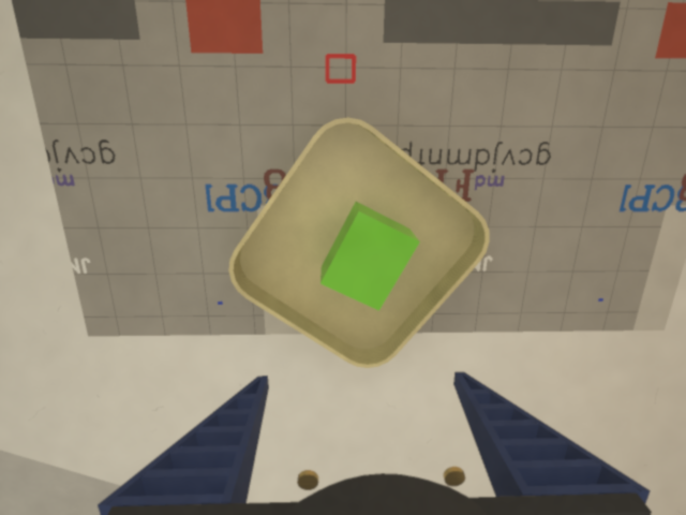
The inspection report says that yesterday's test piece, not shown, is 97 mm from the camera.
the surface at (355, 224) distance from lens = 240 mm
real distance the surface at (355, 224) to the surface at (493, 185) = 105 mm
